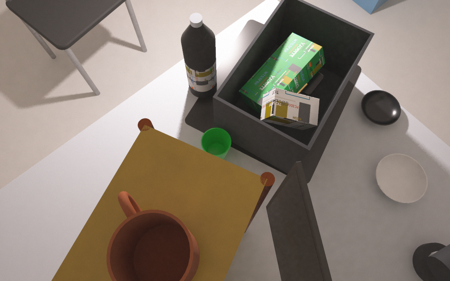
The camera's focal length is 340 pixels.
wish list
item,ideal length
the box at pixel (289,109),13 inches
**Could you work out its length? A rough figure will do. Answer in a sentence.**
It's about 5 inches long.

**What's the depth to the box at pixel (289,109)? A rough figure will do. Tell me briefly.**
Roughly 32 inches.

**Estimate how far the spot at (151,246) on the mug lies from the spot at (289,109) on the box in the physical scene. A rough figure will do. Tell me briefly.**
Estimated: 21 inches.

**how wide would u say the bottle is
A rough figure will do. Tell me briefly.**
Somewhere near 3 inches.

